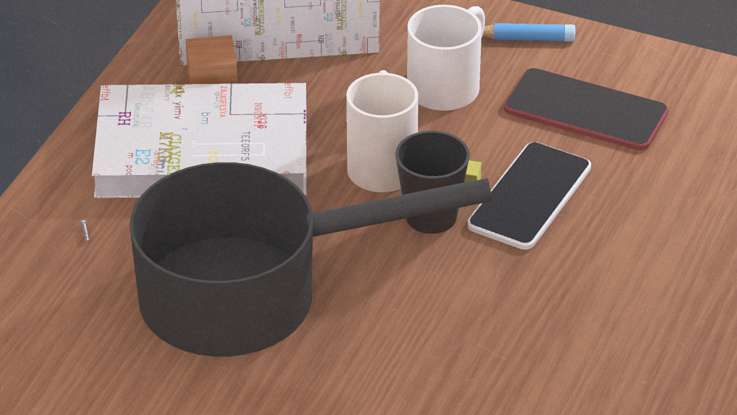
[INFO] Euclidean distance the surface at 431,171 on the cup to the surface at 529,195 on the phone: 10 cm
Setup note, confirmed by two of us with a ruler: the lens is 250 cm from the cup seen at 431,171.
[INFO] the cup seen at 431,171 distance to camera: 250 cm
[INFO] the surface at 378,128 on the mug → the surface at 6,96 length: 148 cm
